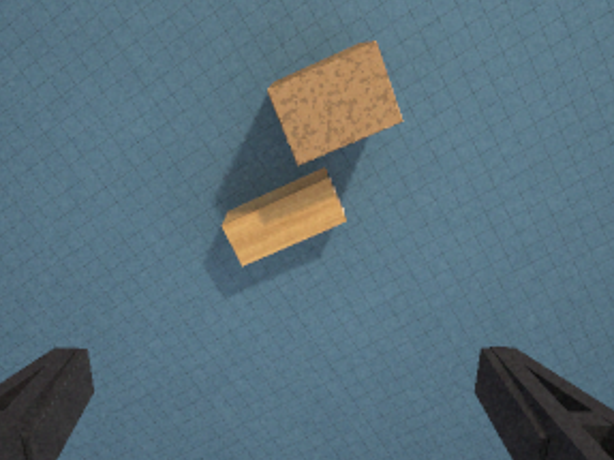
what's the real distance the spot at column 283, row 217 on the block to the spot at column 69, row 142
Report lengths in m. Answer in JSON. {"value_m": 0.19}
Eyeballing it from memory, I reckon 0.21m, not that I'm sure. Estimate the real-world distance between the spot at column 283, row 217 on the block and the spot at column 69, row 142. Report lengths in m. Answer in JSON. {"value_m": 0.19}
